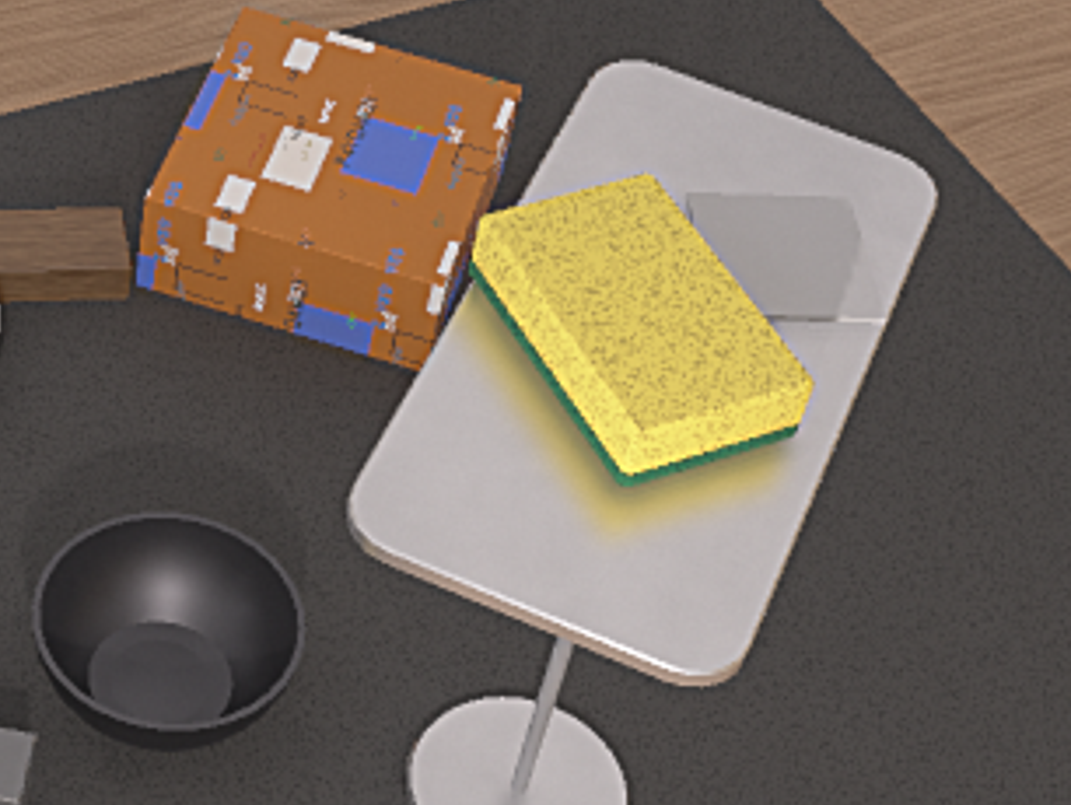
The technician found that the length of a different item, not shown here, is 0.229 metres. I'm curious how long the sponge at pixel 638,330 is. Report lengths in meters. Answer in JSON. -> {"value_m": 0.113}
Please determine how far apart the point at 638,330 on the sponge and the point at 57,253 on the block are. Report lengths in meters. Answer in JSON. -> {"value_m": 0.474}
